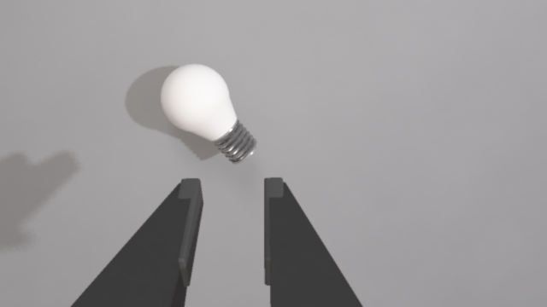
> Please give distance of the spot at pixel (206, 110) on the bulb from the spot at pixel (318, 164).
~8.2 centimetres
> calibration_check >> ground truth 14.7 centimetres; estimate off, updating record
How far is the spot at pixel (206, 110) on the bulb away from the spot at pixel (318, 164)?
14.7 centimetres
